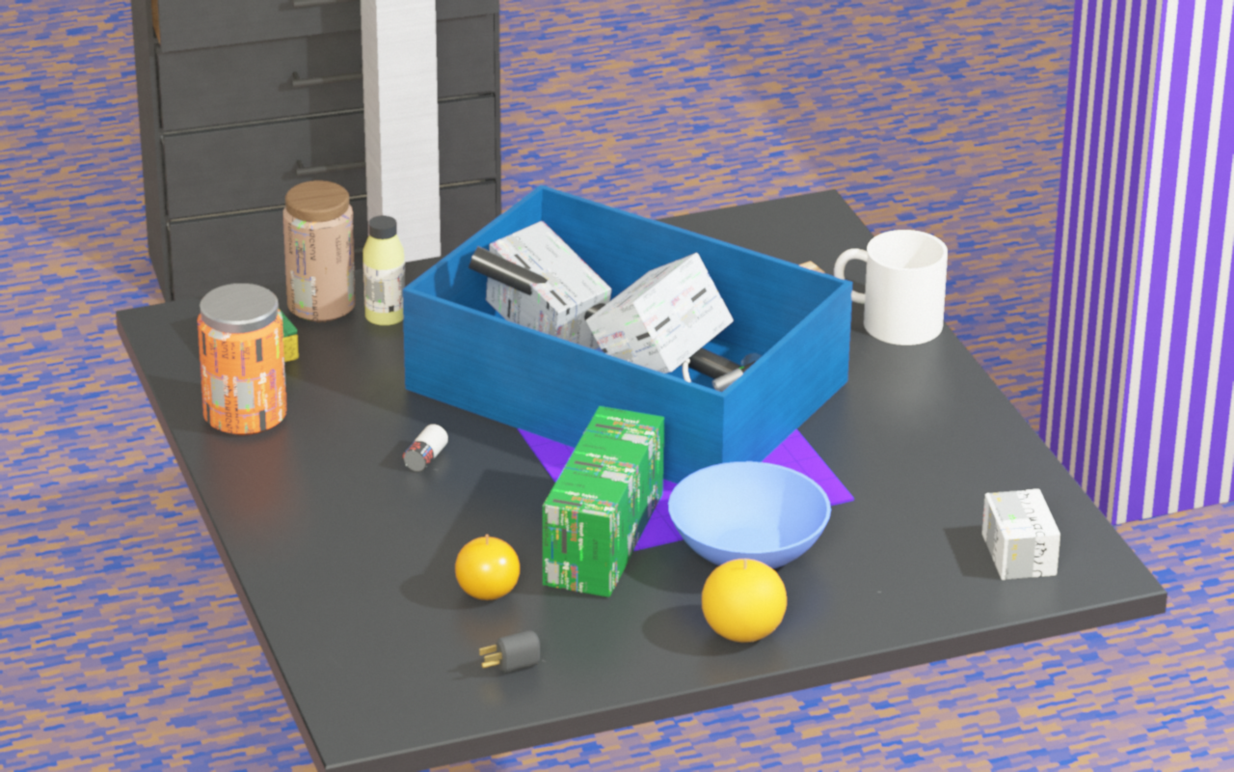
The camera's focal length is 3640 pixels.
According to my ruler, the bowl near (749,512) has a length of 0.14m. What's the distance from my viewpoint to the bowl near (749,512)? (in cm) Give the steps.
Actual size ≈ 14.0 cm (as stated)
Opposite edges: (670, 511), (829, 517)
Size in pixels = √((829 - 670)² + (517 - 511)²) = 159 px
Distance = focal length · actual size / size in pixels = 3640 · 14.0 / 159 = 320.5 cm
